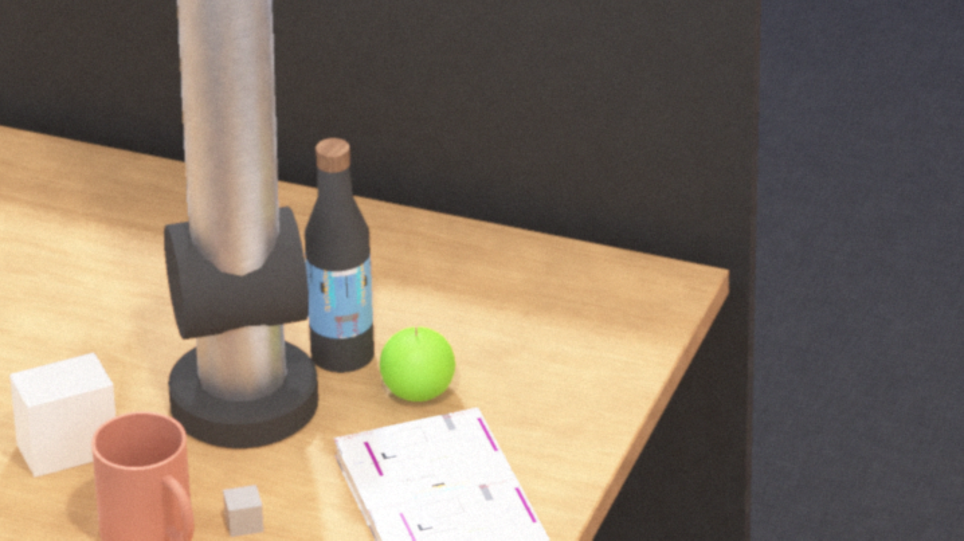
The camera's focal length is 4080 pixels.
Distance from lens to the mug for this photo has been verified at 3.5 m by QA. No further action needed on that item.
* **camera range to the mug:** 3.5 m.
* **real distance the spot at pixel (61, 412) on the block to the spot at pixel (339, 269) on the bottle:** 0.3 m.
